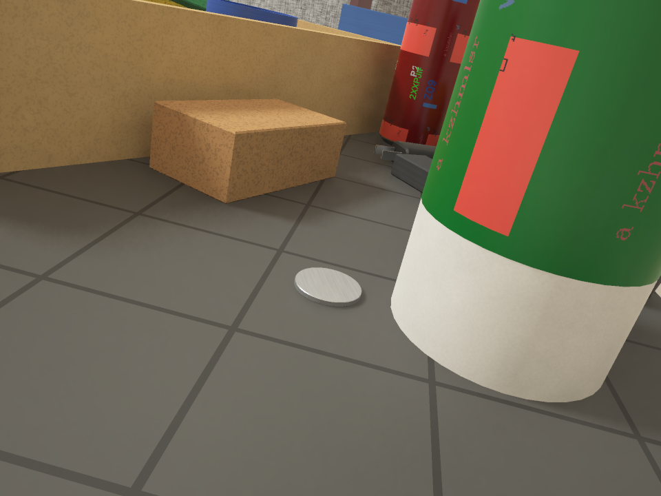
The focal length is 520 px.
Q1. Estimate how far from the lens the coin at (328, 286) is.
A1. About 0.185 m.

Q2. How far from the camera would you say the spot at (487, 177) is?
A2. I'd say 0.14 m.

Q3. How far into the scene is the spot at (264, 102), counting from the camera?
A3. About 0.303 m.

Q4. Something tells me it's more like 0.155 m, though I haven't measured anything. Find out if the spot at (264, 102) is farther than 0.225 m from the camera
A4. Yes.

